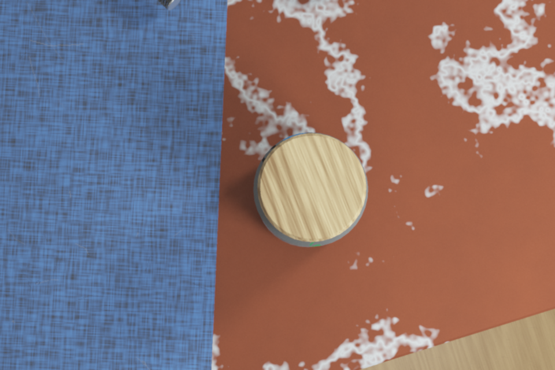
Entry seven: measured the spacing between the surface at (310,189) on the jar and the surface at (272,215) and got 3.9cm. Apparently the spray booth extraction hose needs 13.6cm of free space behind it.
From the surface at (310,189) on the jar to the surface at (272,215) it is 3.9cm.
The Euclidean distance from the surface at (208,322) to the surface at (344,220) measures 19.9cm.
